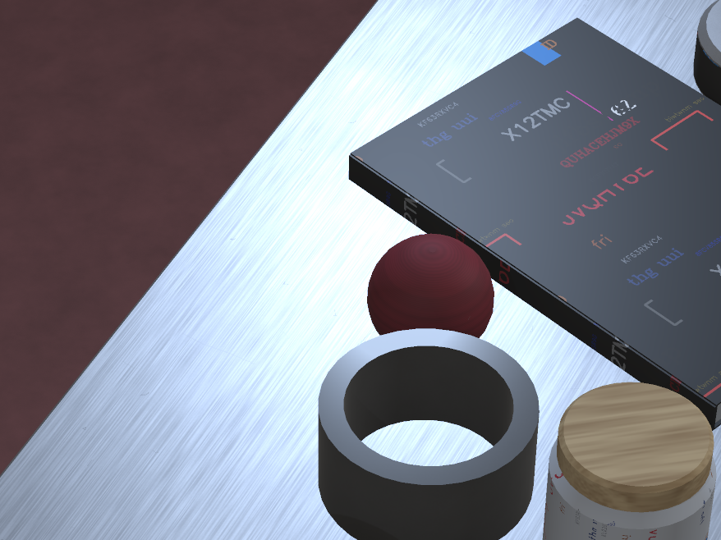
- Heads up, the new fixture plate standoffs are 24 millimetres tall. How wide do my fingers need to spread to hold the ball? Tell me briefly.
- Edge to edge, the ball spans 58 millimetres.
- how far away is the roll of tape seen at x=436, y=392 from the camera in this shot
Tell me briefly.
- Measured from the camera, the roll of tape seen at x=436, y=392 is 1303 millimetres away.
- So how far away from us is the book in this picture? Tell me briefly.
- The distance between the lens and the book is 1403 millimetres.
